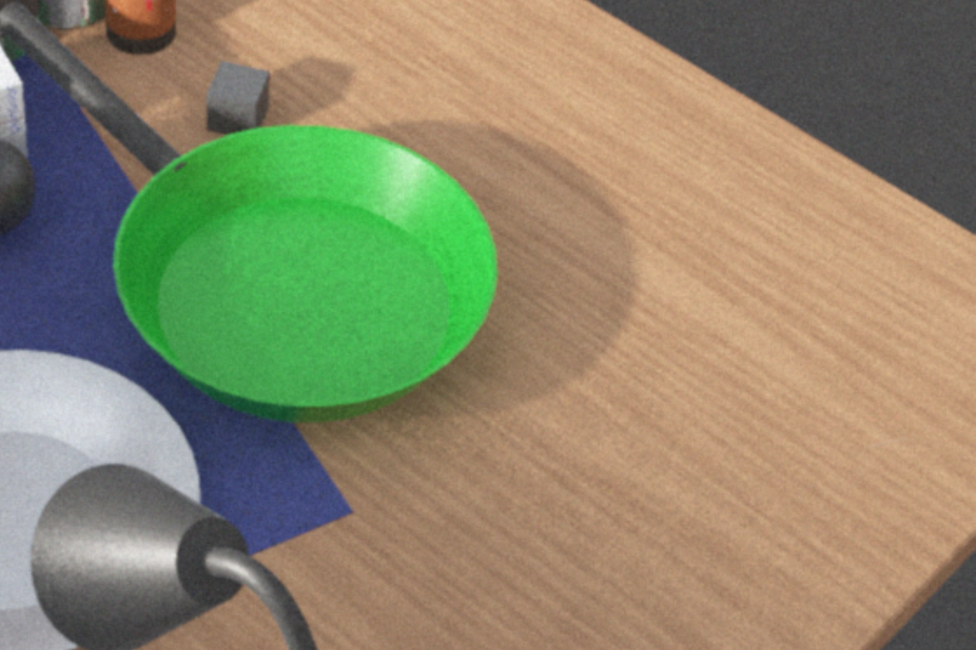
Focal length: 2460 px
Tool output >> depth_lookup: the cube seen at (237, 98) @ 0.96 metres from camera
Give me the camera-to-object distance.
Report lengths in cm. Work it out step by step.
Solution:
Distance = 96.0 cm (from the question)
No estimate is needed, so the answer is 96.0 cm.
